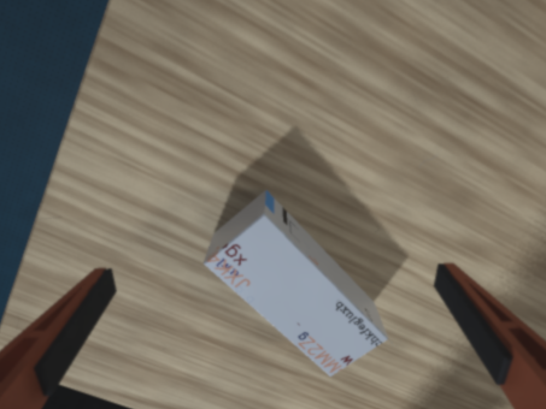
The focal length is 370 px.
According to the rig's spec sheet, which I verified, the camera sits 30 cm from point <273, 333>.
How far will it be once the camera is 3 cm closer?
27 cm
